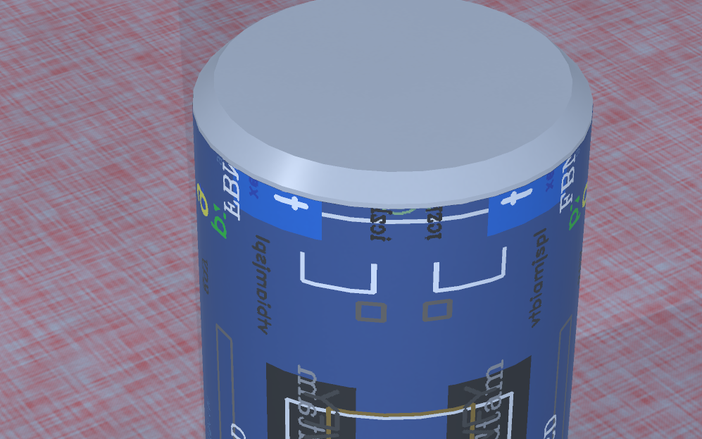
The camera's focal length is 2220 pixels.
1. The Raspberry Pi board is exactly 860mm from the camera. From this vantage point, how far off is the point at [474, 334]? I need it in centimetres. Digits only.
39.9
